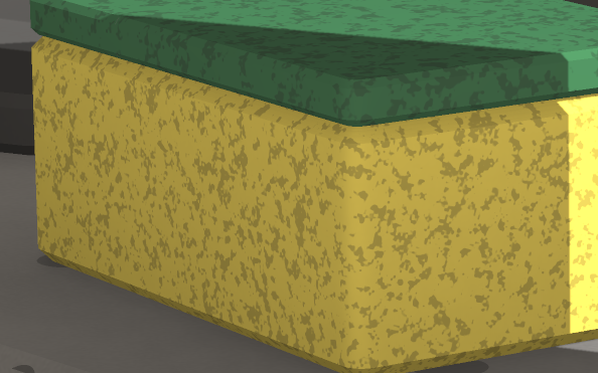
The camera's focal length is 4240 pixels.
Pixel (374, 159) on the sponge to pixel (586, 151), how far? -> 0.03 metres.
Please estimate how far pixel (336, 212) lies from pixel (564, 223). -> 0.03 metres.
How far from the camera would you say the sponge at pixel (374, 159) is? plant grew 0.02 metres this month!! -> 0.53 metres.
